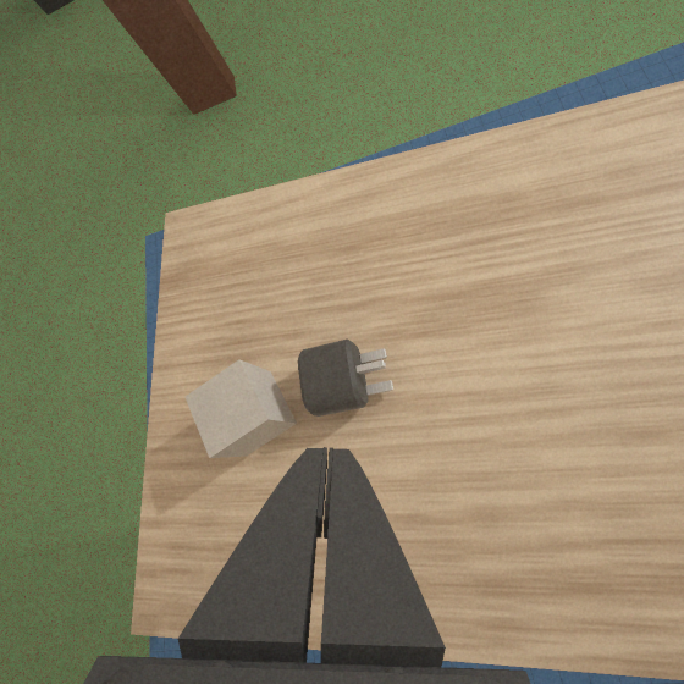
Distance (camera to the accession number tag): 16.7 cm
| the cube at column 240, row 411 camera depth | 23.6 cm |
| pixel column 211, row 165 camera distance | 157.6 cm |
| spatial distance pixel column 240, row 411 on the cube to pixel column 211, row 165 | 161.8 cm |
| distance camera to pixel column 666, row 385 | 21.5 cm |
